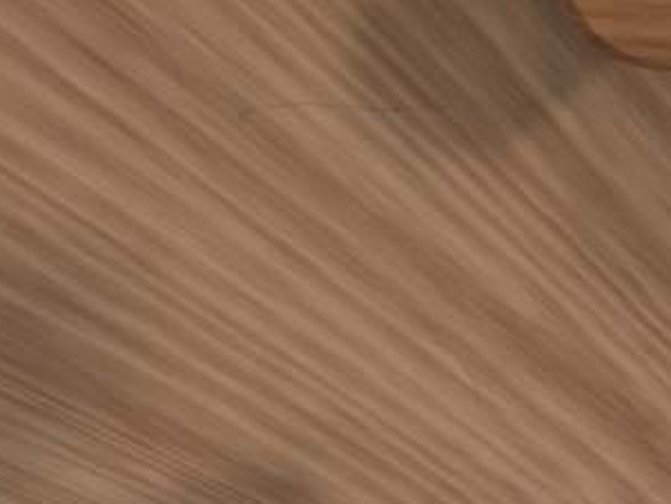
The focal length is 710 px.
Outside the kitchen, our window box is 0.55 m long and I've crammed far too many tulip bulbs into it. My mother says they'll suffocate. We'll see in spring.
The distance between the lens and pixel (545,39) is 0.08 m.
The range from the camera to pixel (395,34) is 0.081 m.
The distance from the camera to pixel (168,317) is 0.113 m.
